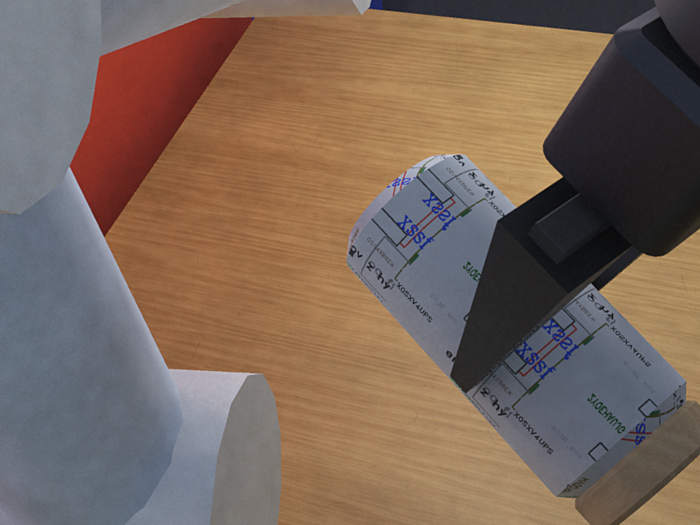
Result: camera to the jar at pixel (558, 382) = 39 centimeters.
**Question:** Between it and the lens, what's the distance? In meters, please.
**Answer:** 0.39 metres

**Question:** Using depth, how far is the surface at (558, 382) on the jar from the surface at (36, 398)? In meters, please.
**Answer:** 0.171 metres

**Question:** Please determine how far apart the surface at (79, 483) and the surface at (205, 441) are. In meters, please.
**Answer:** 0.056 metres

